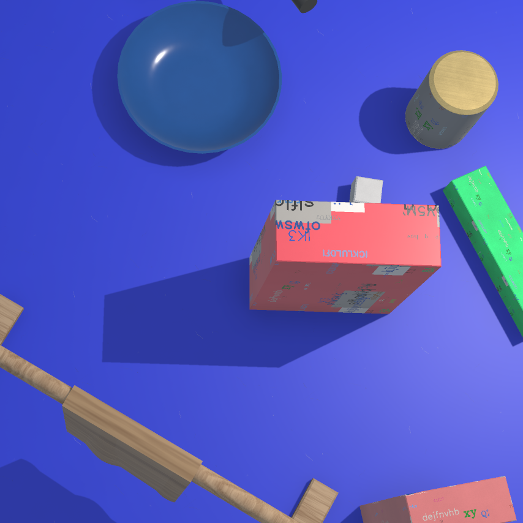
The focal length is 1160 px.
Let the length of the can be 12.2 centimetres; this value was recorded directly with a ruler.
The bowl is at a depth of 133.5 centimetres.
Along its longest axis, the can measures 12.2 centimetres.
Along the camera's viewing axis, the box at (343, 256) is 107.2 centimetres out.
